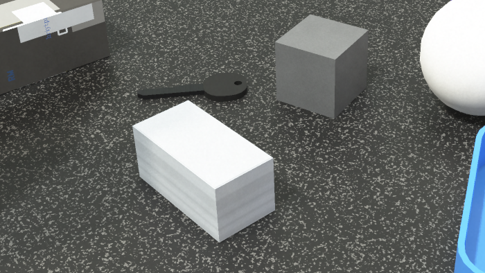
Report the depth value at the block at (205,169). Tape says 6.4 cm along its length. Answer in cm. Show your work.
Physical size: about 6.4 cm (from the question)
Edges: (147, 118), (265, 216)
Apparent size = sqrt((265 - 147)^2 + (216 - 118)^2) = 153 px
Focal length: about 850 px
Distance from the camera = focal length * physical size / apparent size = 850 * 6.4 / 153 = 35.6 cm
